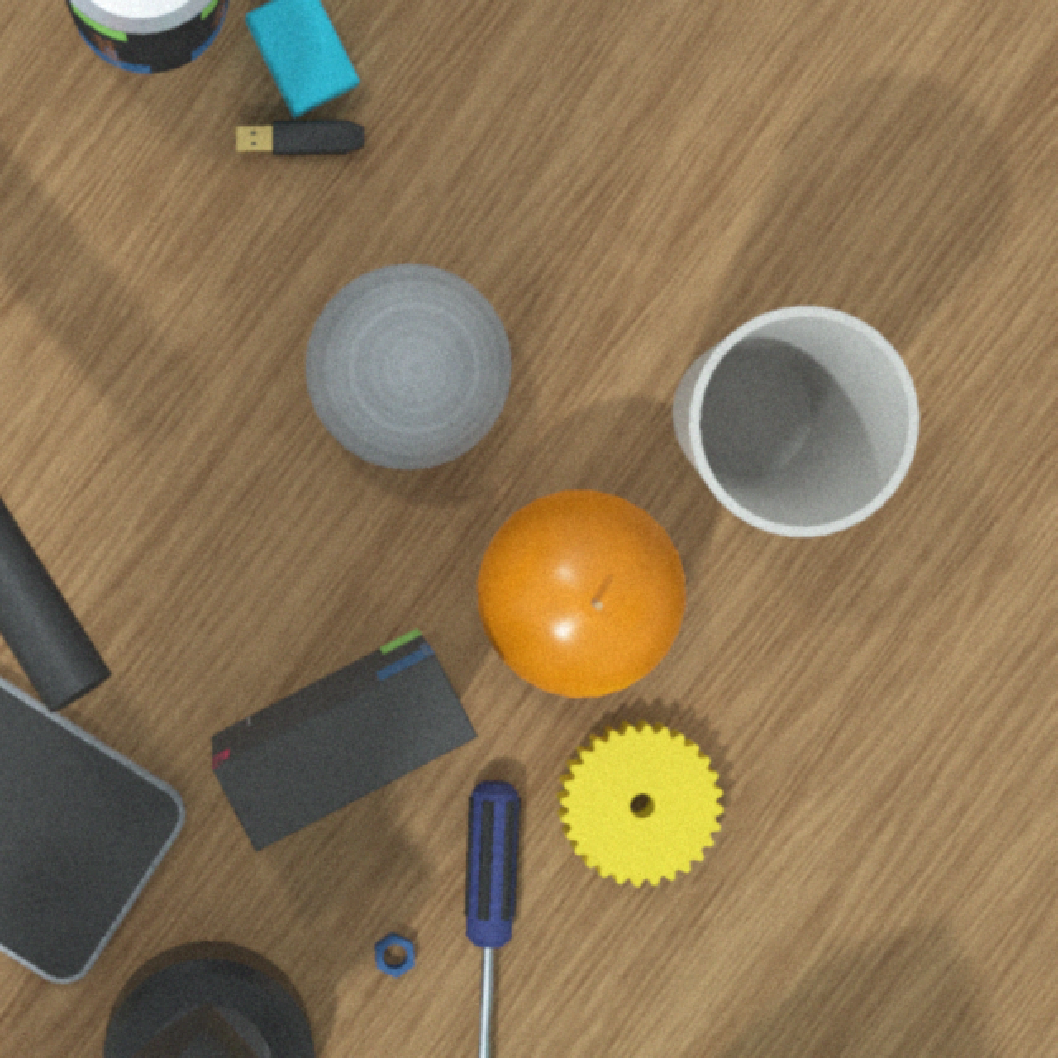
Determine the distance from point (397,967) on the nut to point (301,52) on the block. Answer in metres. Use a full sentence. Point (397,967) on the nut and point (301,52) on the block are 0.309 metres apart.
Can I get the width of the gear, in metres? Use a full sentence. The width across the gear works out to 0.053 metres.
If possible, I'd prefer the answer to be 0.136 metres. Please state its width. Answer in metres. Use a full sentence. Width-wise, the gear comes in at 0.053 metres.
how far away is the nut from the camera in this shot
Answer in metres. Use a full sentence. The camera is separated from the nut by 0.947 metres.
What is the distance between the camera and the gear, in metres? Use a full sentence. The gear is at a depth of 0.937 metres.
